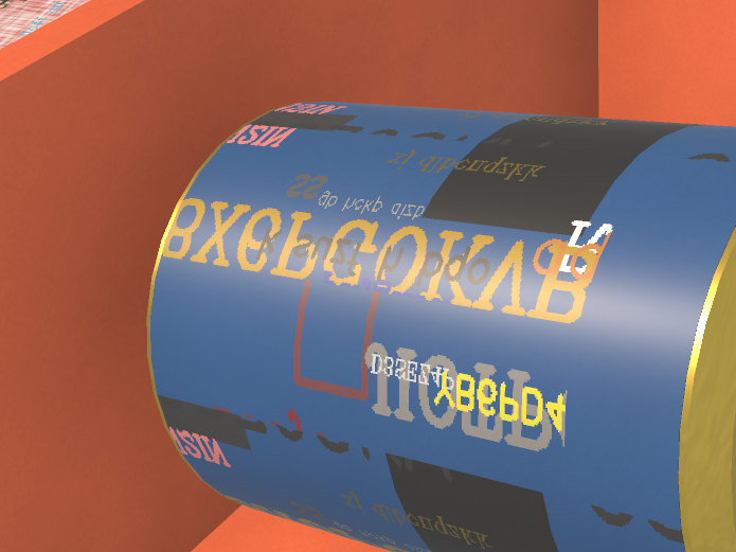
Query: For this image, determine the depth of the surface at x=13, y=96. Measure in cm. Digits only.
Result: 24.4
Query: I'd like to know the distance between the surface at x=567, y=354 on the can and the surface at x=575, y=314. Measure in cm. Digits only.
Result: 0.5
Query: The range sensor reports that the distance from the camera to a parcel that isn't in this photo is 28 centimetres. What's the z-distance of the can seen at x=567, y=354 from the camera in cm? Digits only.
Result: 19.7
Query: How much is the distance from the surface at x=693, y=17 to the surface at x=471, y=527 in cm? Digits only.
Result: 19.4
